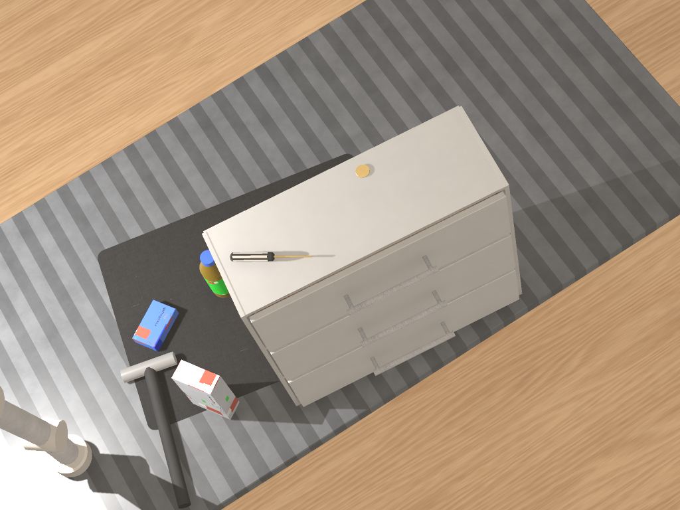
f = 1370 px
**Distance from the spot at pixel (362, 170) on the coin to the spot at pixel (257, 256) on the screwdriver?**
0.23 meters.

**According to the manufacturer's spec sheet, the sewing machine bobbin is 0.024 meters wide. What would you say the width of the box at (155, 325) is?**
0.06 meters.

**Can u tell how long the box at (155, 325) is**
0.09 meters.

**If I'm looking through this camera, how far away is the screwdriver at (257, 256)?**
2.24 meters.

